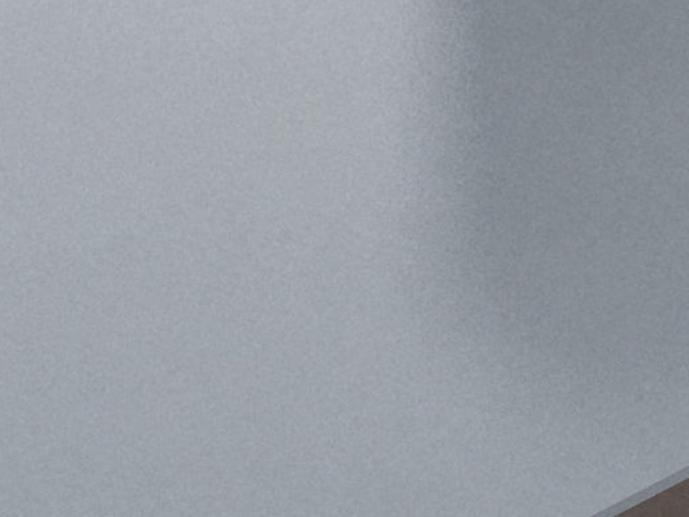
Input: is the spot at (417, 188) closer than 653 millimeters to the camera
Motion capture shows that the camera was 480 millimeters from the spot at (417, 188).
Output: yes
